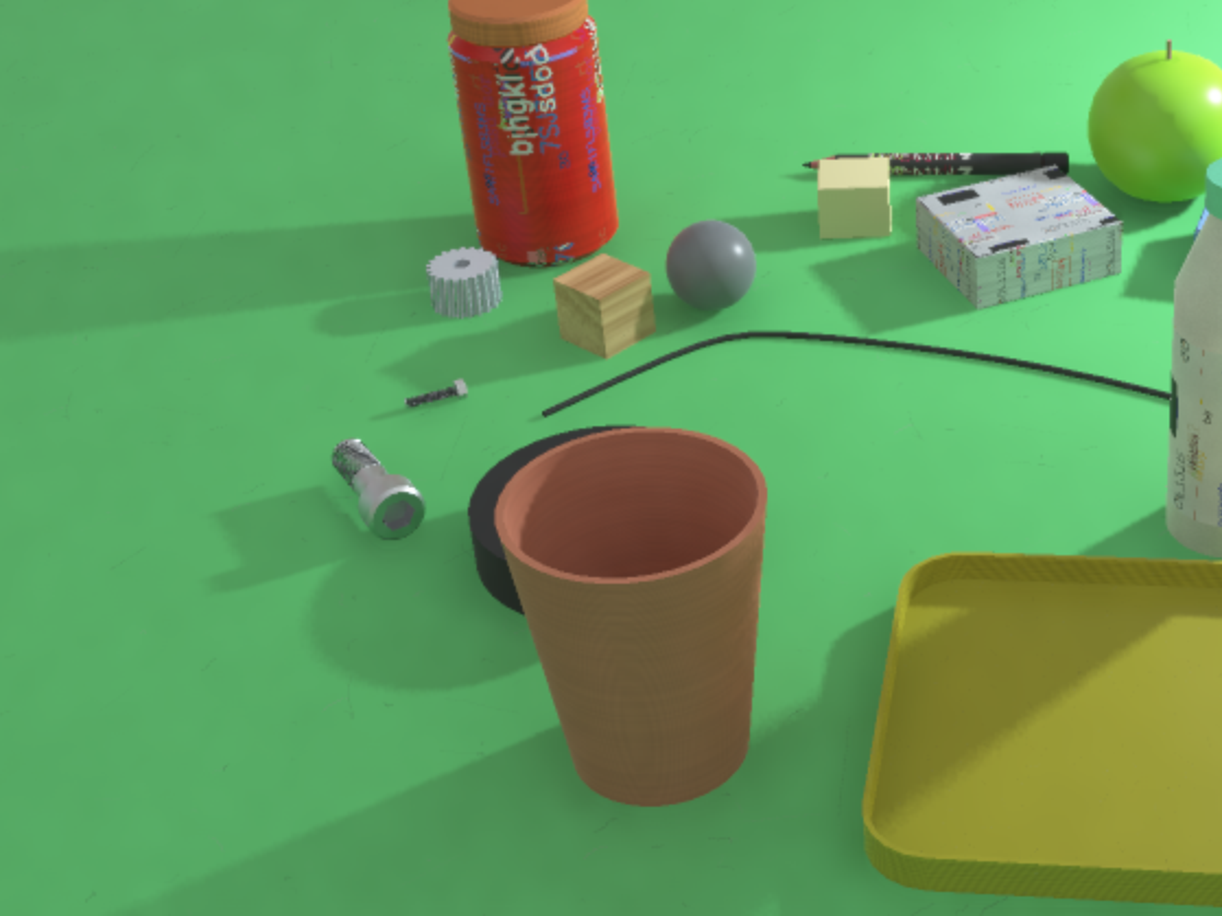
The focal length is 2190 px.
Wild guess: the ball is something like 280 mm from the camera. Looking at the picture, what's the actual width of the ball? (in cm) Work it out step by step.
Distance ≈ 102.0 cm
Edge pixels: (665, 265), (755, 265)
Size in pixels = 755 − 665 = 90 px
Real size = distance × size in pixels / focal length = 102.0 × 90 / 2190 = 4.2 cm
